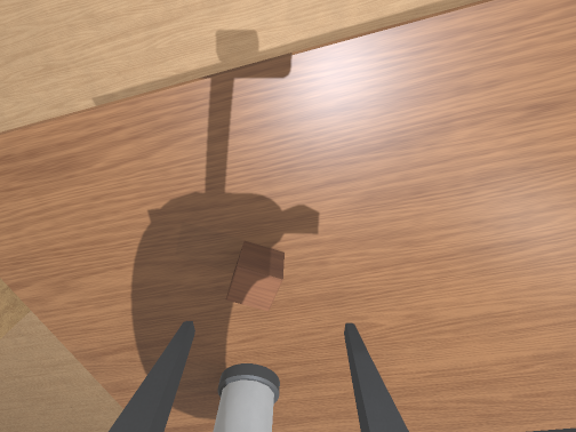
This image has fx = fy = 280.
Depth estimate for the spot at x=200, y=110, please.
Roughly 23.5cm
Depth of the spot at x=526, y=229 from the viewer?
Roughly 28.2cm
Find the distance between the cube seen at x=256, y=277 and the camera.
Roughly 26.2cm
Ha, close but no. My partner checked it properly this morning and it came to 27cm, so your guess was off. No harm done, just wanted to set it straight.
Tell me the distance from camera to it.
27cm
